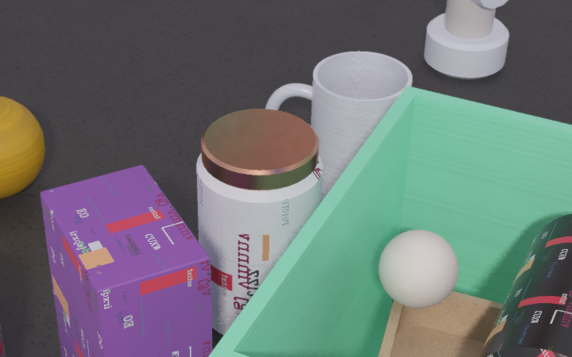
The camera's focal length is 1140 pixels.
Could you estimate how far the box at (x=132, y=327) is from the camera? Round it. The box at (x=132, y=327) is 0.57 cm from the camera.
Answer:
That 0.57 cm doesn't fit this picture. I'd estimate 0.57 m.
